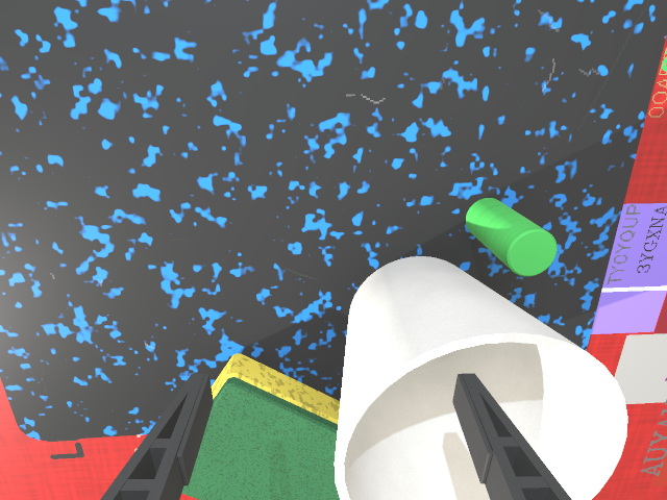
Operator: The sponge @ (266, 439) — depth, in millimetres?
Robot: about 204mm
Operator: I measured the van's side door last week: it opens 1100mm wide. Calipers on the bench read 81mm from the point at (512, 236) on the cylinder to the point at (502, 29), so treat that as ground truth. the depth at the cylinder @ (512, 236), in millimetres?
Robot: about 157mm
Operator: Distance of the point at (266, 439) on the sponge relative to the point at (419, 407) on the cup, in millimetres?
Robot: about 73mm
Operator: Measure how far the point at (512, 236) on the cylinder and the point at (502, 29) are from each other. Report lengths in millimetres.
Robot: 81mm
